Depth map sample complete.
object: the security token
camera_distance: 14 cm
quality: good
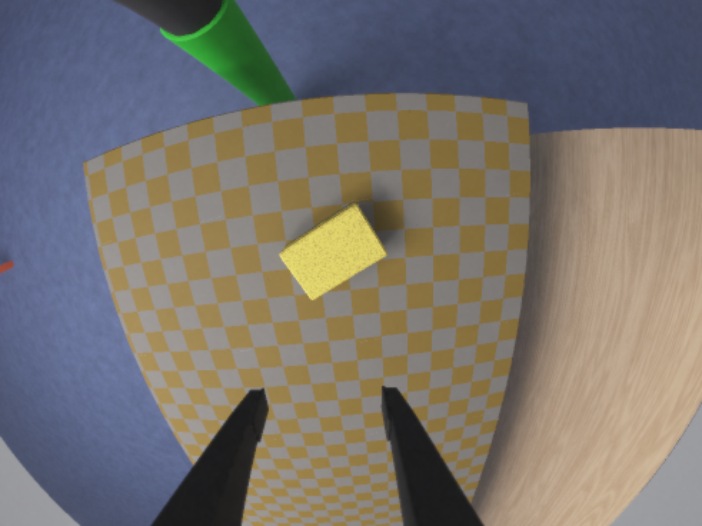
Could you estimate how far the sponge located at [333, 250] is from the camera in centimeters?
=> 31.4 cm.
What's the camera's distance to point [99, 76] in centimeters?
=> 85.4 cm.
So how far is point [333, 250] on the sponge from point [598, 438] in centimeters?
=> 67 cm.
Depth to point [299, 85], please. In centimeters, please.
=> 95.1 cm.
